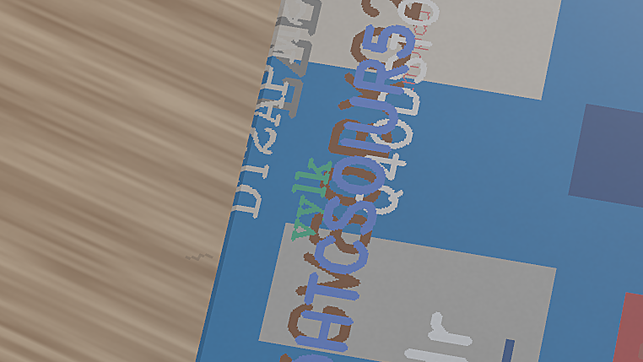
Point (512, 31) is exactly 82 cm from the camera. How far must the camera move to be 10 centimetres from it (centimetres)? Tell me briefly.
That comes to 72 centimetres.
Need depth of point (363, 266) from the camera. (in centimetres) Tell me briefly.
79.8 centimetres.
